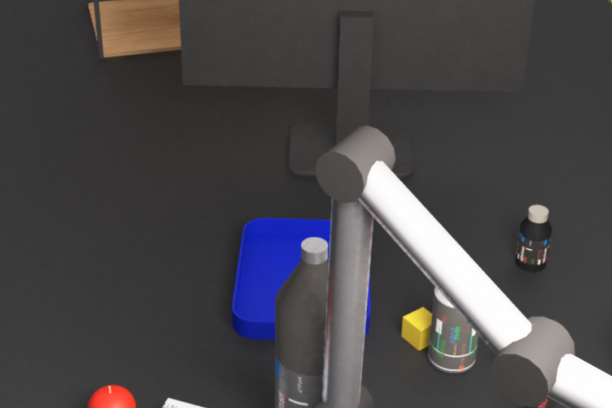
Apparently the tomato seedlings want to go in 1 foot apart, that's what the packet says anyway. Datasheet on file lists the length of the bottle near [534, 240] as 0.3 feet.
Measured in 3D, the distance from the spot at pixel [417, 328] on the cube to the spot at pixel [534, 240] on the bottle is 0.7 feet.
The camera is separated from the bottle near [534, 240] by 4.8 feet.
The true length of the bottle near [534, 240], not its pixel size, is 0.3 feet.
